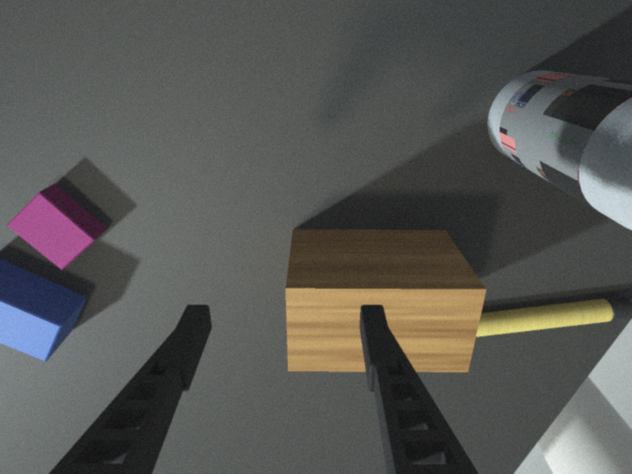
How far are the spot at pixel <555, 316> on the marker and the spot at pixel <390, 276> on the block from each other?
approx. 12.7 centimetres

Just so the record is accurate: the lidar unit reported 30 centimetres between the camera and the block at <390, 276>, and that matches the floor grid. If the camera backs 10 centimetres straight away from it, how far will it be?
40 centimetres

